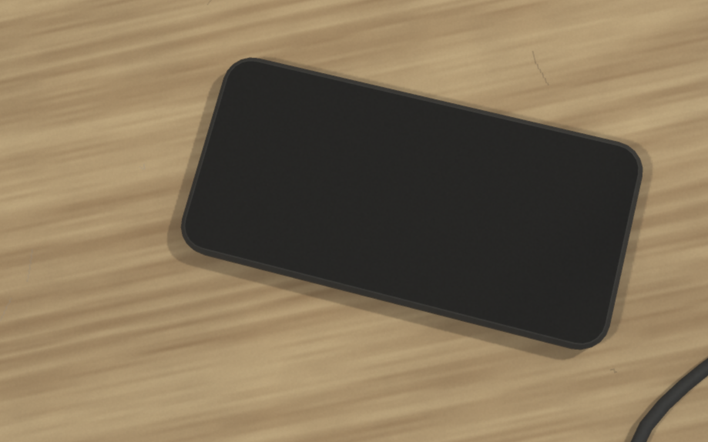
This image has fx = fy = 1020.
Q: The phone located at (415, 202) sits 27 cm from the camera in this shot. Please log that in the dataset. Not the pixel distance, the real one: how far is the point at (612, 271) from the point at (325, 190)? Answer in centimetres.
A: 7.8 cm
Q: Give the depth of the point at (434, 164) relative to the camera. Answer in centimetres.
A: 27.1 cm
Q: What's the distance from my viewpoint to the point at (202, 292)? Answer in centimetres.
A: 27.7 cm
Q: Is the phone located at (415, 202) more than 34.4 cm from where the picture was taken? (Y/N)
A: N
